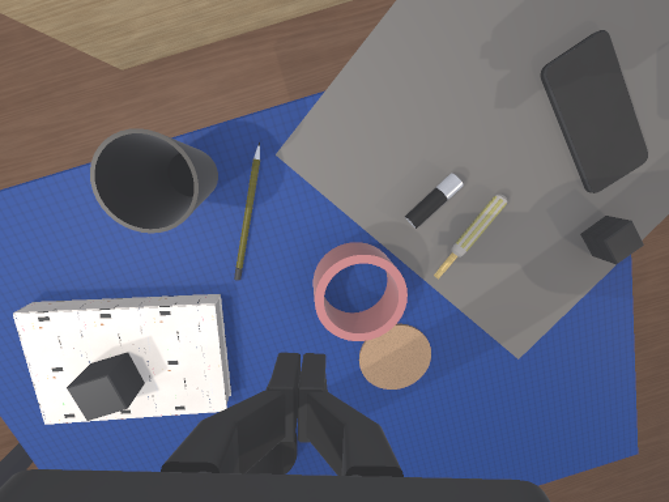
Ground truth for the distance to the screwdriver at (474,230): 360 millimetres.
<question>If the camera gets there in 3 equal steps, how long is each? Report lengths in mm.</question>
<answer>120</answer>
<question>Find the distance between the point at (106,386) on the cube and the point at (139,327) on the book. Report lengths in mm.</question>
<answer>58</answer>
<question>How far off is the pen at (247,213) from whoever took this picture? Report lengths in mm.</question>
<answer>343</answer>
